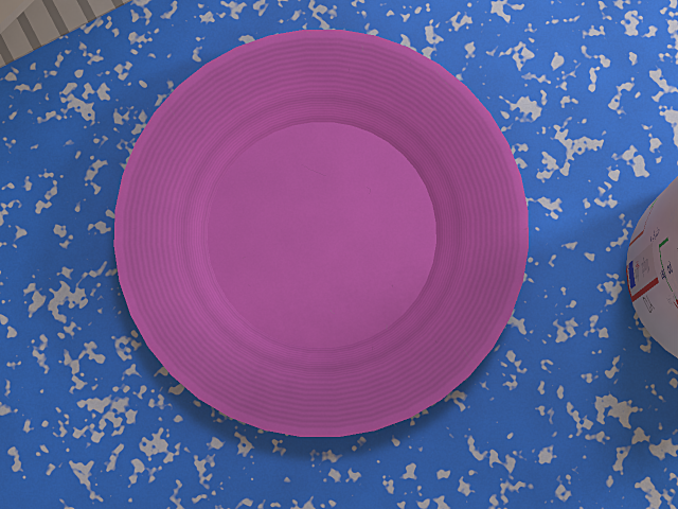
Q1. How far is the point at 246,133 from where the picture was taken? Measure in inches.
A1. That's 23.2 inches.

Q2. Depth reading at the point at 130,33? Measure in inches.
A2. The depth is 23.7 inches.

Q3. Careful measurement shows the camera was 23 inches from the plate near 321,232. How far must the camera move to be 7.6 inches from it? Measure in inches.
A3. It works out to 15.4 inches.

